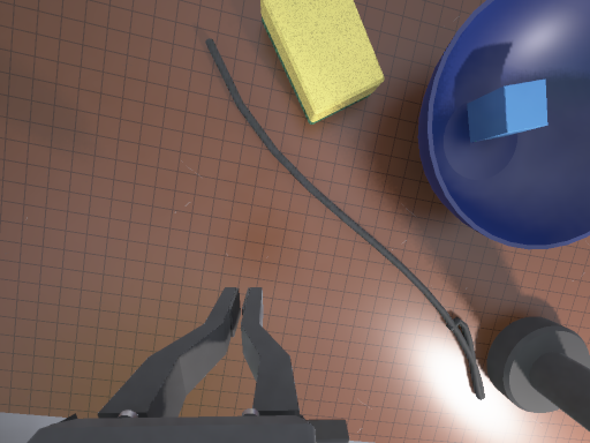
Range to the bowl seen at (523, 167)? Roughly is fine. approx. 8 inches
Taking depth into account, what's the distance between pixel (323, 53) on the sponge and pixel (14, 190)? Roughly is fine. approx. 10 inches
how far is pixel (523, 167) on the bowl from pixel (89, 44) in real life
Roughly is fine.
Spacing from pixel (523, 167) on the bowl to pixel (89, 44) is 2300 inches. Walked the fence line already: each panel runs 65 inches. Roughly 15 inches. The 2300 inches figure must have the wrong number or unit.
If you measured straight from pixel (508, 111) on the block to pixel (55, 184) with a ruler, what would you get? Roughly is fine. approx. 14 inches
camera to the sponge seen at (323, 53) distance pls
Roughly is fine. approx. 6 inches
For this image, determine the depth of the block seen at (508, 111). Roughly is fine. approx. 7 inches
